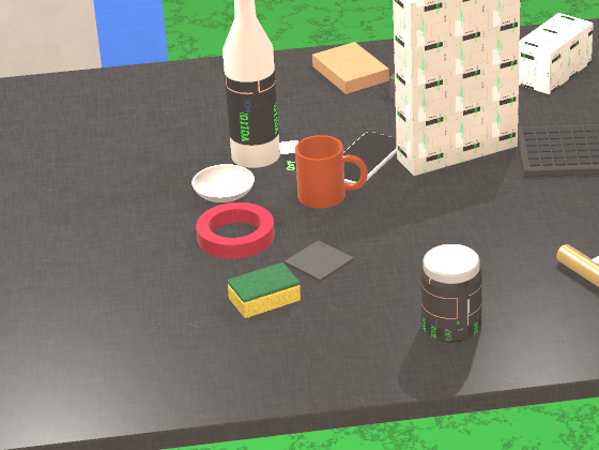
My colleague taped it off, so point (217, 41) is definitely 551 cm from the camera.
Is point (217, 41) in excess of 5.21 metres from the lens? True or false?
True
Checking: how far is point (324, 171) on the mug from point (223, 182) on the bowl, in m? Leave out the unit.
0.2
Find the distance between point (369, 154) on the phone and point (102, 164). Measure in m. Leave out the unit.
0.46
